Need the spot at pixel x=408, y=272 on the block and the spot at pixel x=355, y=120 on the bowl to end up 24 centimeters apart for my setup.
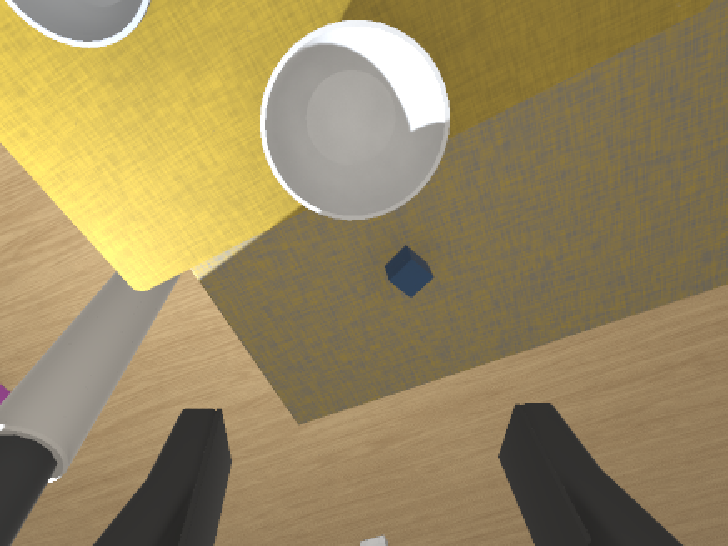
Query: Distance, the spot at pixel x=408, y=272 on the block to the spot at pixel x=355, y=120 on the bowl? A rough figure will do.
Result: 12 centimeters
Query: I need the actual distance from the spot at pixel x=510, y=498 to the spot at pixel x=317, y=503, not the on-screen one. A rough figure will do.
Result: 96 centimeters
